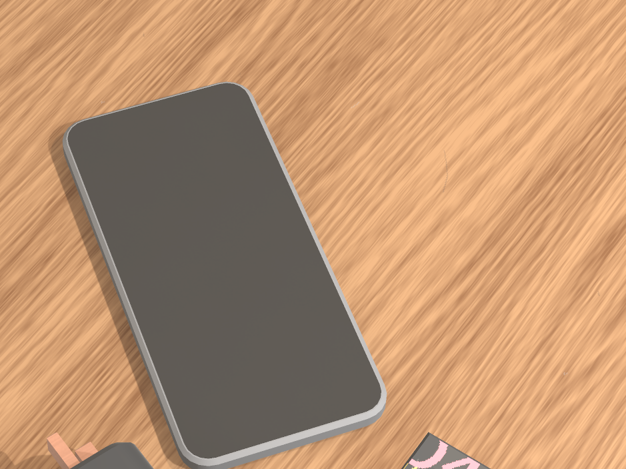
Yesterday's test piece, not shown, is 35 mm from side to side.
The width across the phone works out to 75 mm.
